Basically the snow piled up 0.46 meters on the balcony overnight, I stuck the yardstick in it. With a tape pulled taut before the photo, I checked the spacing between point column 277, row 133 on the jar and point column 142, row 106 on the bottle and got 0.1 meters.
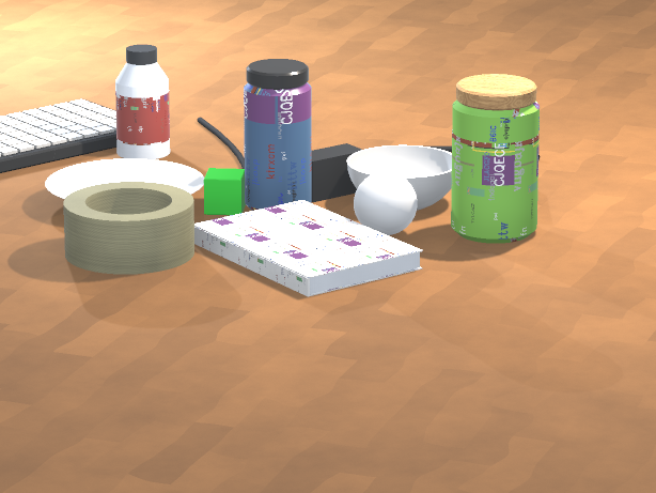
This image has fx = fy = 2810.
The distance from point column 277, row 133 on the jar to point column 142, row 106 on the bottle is 0.1 meters.
